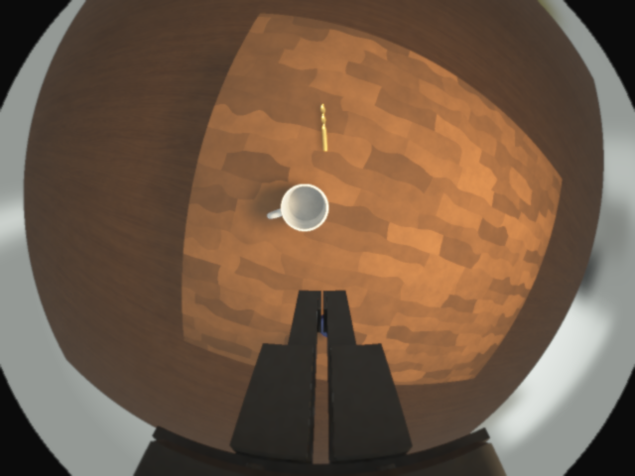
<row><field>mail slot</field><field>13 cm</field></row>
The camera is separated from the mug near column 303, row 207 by 46 cm.
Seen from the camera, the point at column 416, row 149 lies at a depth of 44 cm.
